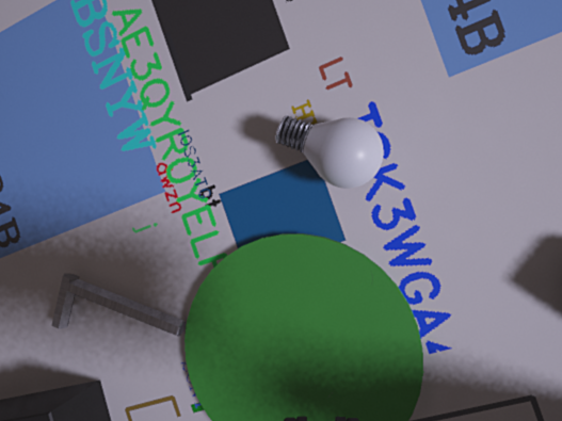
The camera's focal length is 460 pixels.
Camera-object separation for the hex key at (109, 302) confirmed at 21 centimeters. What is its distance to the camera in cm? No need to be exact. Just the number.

21

